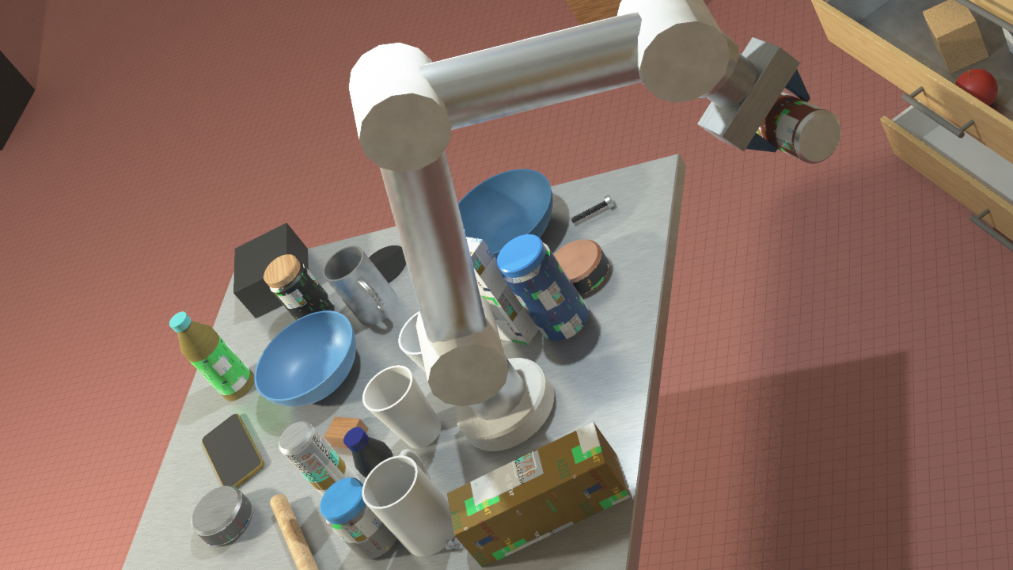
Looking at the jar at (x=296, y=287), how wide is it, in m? The jar at (x=296, y=287) has a width of 0.06 meters.
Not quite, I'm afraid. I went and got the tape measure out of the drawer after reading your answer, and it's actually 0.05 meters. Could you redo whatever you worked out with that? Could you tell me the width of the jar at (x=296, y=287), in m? Width-wise, the jar at (x=296, y=287) comes in at 0.05 meters.
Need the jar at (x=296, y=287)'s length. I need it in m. Along its longest axis, the jar at (x=296, y=287) measures 0.08 meters.
